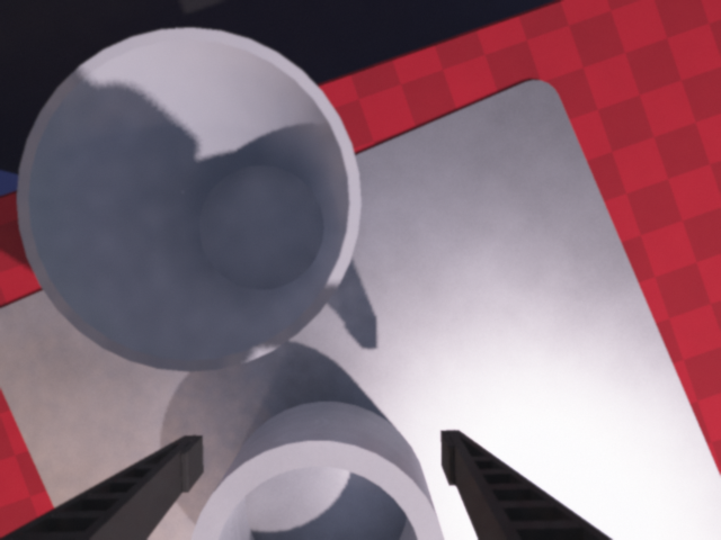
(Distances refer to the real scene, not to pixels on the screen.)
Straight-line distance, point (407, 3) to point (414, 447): 0.497 metres.
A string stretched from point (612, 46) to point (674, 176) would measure 0.067 metres.
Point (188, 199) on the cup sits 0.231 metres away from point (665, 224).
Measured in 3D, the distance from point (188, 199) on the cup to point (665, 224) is 0.231 metres.
